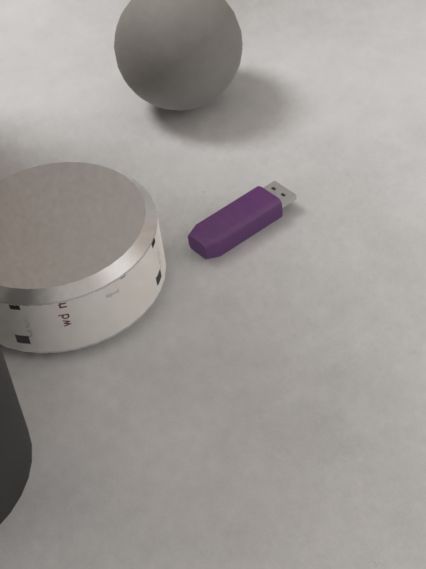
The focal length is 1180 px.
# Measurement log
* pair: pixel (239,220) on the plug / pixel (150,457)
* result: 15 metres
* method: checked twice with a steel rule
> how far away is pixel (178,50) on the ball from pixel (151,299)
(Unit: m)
0.128 metres.
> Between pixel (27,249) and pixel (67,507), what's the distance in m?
0.106 metres.
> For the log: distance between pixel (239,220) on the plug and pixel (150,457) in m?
I think there's been a mix-up: it looks like 0.12 metres, not 15 metres.
